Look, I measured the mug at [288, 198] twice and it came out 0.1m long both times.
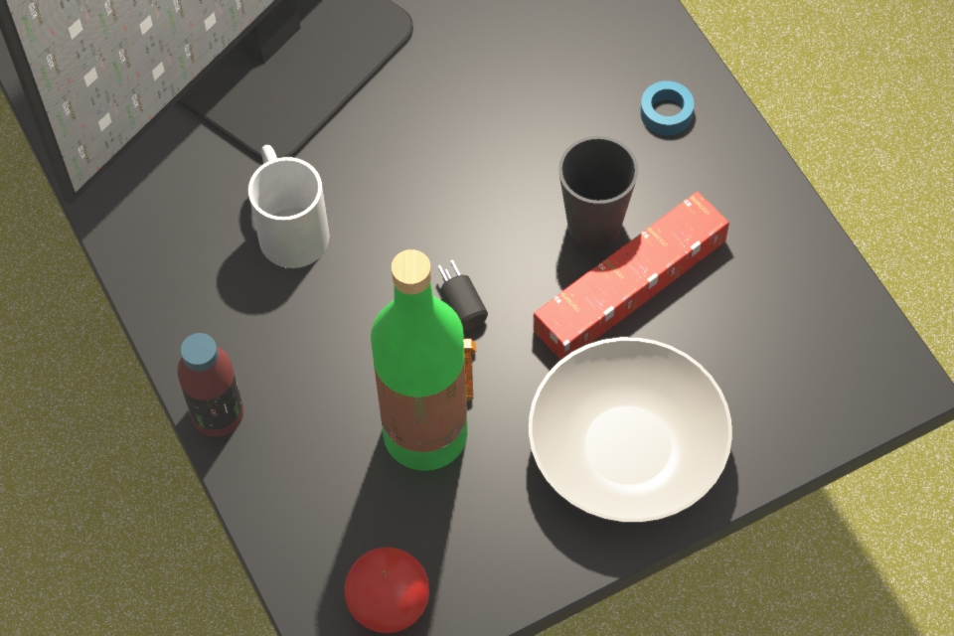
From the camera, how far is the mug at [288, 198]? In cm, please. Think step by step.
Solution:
Real span ≈ 10.0 cm (given)
Opposite edges: (280, 158), (297, 267)
Apparent span = √((297 - 280)² + (267 - 158)²) = 110 px
Focal length ≈ 2040 px
Distance from the camera = focal length × real span / apparent span = 2040 × 10.0 / 110 = 185.5 cm
